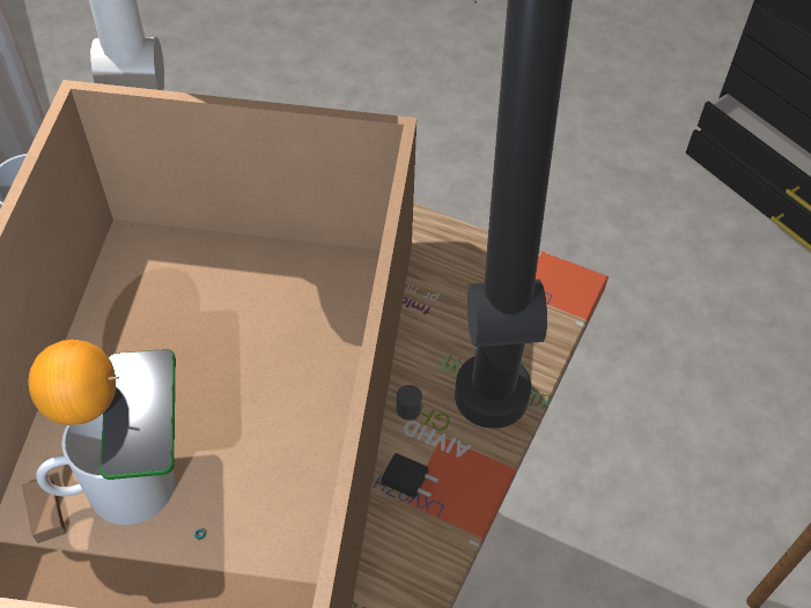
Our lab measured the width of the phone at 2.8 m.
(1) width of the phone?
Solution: About 2.8 in, going by the photo. Is 2.8 m a typo?
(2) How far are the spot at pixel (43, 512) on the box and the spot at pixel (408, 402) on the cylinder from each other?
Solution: 15.8 in.
